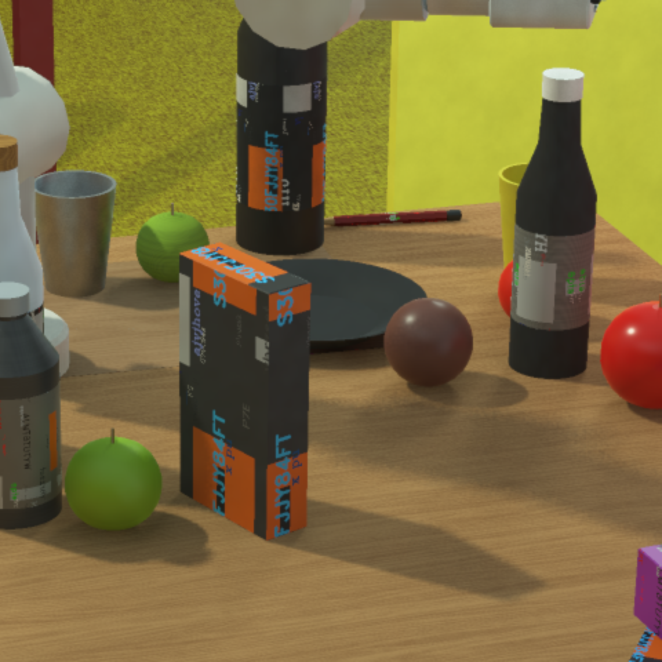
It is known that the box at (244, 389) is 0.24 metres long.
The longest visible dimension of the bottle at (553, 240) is 0.31 metres.
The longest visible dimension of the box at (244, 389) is 0.24 metres.
